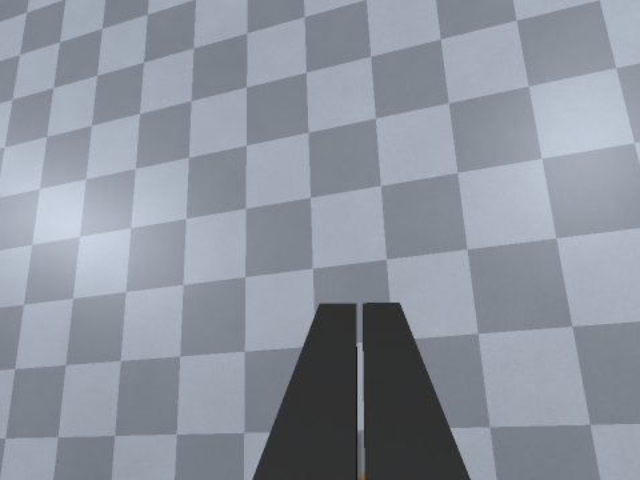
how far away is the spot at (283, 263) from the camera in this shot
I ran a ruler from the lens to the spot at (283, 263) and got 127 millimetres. 127 millimetres
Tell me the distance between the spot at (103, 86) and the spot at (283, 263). 99 millimetres
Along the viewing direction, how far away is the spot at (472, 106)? 118 millimetres
